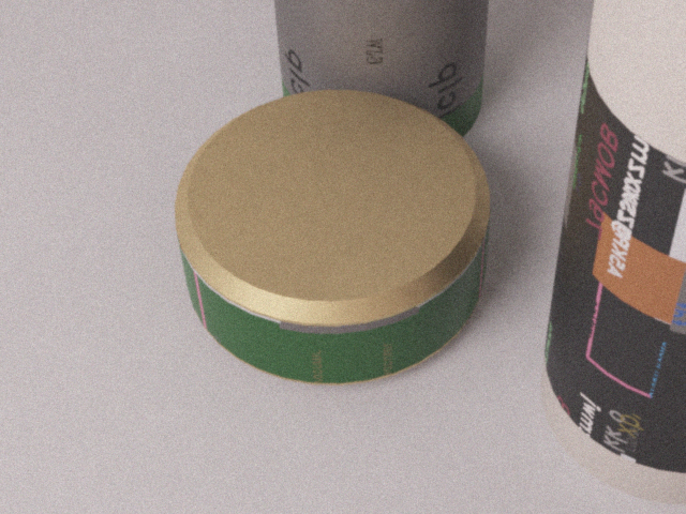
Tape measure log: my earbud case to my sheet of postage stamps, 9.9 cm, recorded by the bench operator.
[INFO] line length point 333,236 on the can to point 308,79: 7 cm
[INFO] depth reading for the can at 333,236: 34 cm
